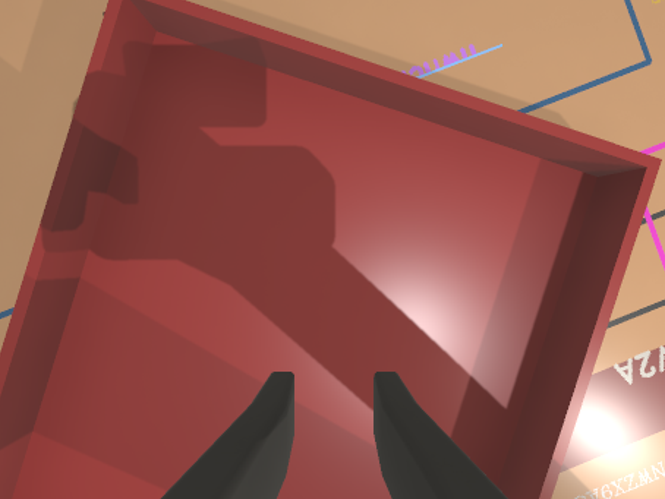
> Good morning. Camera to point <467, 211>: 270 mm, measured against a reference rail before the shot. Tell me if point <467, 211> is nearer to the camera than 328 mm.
Yes.
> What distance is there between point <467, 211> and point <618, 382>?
I get 159 mm.
